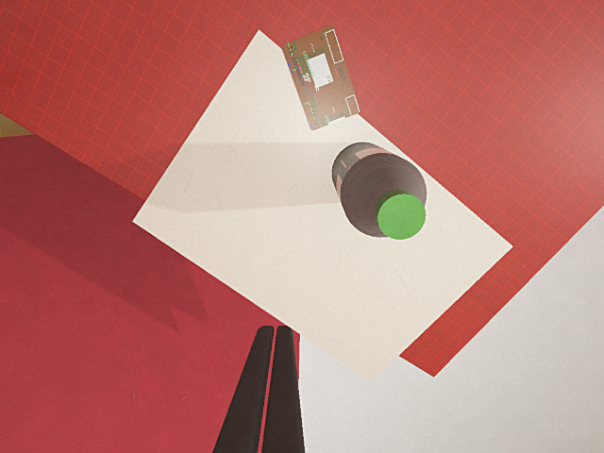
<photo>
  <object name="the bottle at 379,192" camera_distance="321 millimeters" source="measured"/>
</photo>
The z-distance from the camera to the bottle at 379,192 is 321 millimeters.
